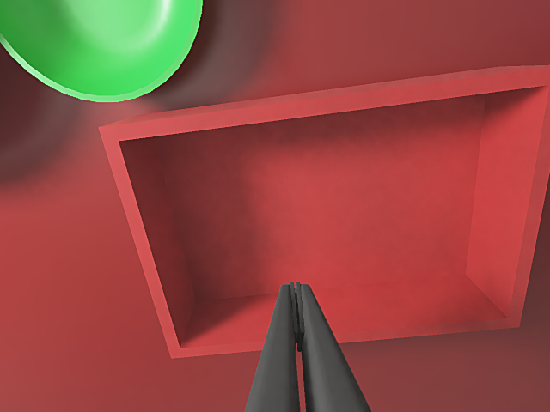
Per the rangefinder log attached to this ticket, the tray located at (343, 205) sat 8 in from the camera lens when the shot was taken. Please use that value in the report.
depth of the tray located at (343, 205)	8 in
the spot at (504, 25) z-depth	7 in
